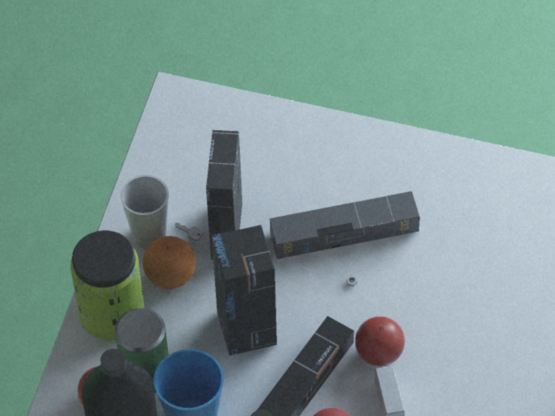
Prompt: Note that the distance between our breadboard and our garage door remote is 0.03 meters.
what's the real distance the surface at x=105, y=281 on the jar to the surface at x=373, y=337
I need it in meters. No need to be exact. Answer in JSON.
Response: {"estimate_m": 0.4}

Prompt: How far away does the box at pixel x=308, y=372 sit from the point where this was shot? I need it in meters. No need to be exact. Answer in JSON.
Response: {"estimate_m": 3}

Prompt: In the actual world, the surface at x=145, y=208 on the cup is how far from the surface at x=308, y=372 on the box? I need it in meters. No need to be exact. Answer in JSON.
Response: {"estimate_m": 0.3}

